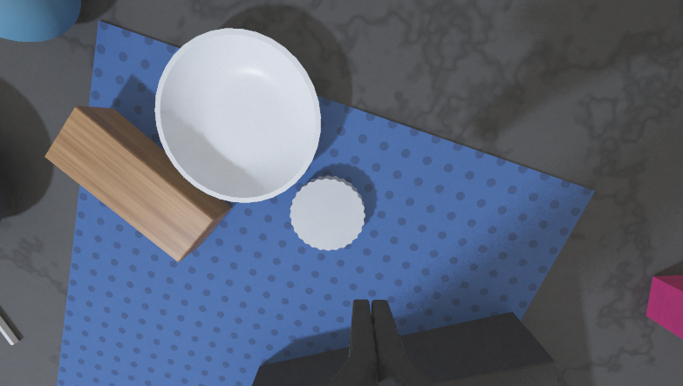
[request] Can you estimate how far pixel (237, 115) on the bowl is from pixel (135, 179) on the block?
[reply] 0.071 metres.
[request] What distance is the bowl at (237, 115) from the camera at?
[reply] 0.175 metres.
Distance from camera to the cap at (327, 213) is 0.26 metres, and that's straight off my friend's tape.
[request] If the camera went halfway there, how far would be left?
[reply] 0.13 metres.
